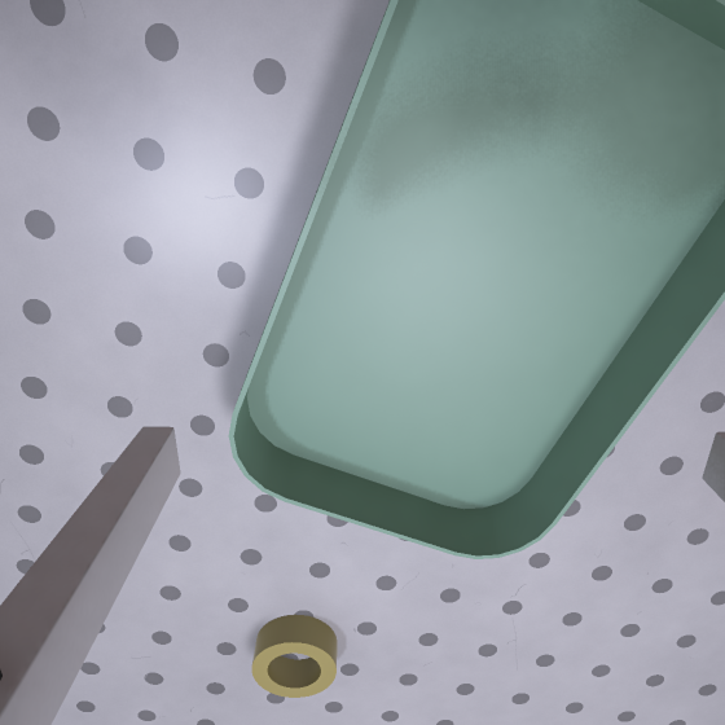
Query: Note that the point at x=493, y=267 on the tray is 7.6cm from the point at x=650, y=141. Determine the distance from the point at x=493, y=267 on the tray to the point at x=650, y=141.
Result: 7.6cm
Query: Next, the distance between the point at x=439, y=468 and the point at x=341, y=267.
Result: approx. 11.7cm
